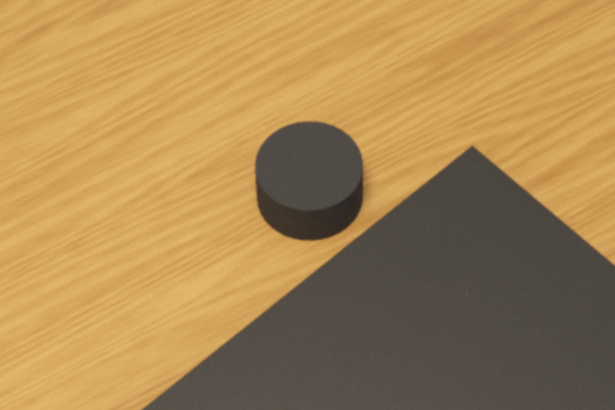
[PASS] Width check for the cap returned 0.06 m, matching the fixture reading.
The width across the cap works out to 0.06 m.
